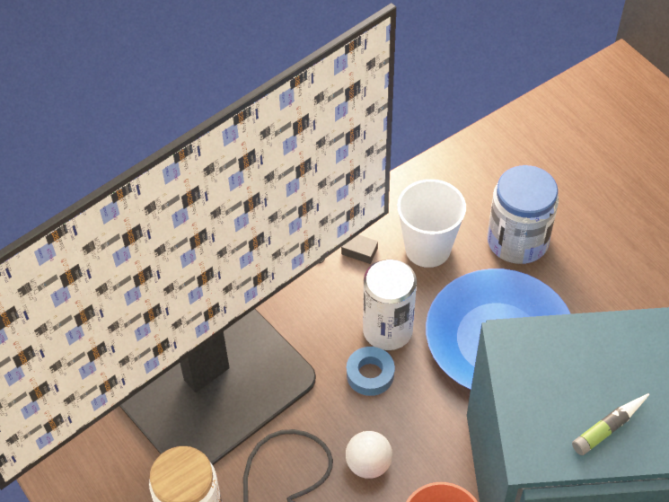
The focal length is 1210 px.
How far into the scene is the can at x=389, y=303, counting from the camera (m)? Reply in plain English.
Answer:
Its depth is about 1.49 m.
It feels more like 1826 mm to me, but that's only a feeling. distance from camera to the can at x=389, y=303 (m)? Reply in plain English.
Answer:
The camera is 1.49 m from the can at x=389, y=303.
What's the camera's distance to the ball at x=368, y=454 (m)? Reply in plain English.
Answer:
1.442 m, roughly.
